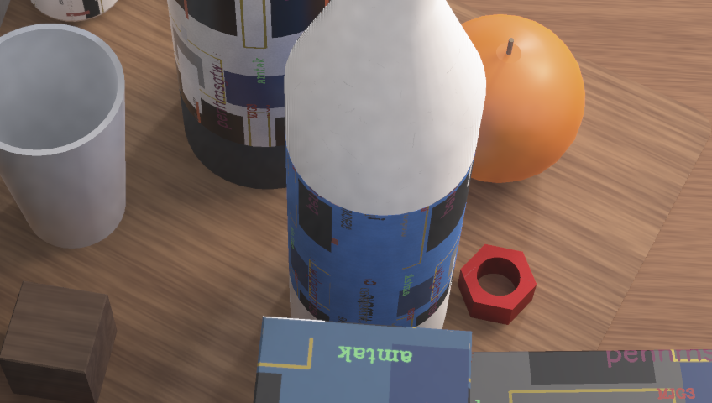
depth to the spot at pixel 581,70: 784 millimetres.
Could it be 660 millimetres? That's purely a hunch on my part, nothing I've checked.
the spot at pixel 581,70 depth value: 784 millimetres.
